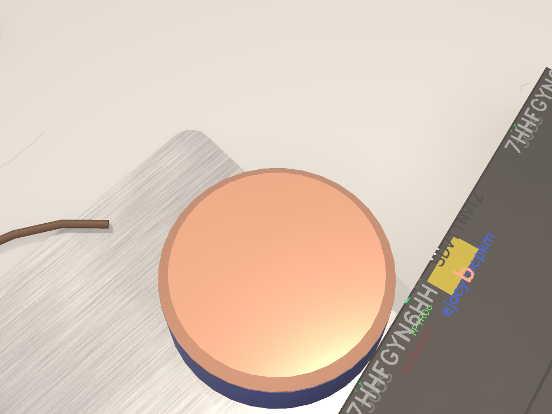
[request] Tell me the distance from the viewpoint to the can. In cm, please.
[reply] 31.7 cm.
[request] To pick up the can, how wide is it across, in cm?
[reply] 8.4 cm.
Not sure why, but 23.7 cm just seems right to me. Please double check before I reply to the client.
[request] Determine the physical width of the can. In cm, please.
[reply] 8.4 cm.
